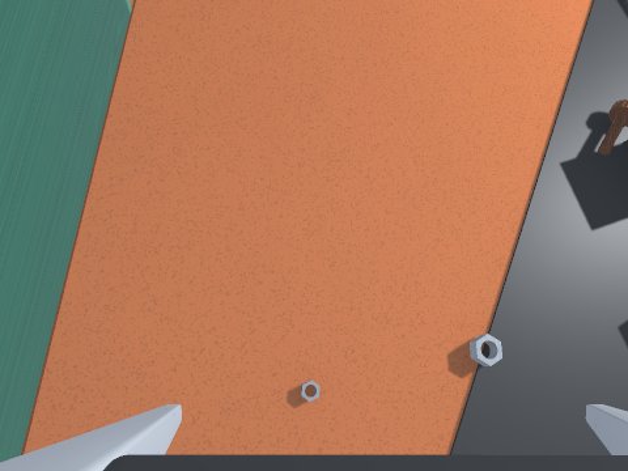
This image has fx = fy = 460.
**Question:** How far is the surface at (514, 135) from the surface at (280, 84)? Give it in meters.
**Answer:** I'd say 0.168 meters.

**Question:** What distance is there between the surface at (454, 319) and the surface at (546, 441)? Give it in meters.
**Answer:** Around 0.086 meters, point to point.

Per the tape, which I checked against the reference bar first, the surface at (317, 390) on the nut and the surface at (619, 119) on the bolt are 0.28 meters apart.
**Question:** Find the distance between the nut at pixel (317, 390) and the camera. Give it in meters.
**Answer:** It's 0.245 meters away.

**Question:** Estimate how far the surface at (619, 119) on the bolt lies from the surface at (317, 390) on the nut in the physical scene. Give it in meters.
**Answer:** I get 0.28 meters.

